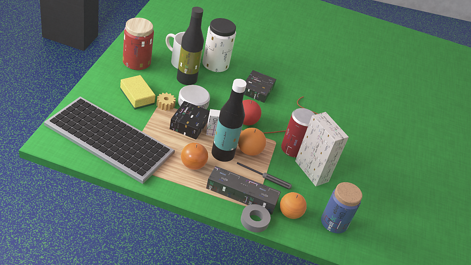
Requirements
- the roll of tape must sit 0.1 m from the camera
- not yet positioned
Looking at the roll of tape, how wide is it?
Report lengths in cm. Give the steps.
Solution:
Distance ~ 126.5 cm
Endpoints: (241, 213), (269, 222)
Apparent size = sqrt((269 - 241)**2 + (222 - 213)**2) = 29 px
Focal length ~ 560 px
Real size = distance * apparent size / focal length = 126.5 * 29 / 560 = 6.6 cm
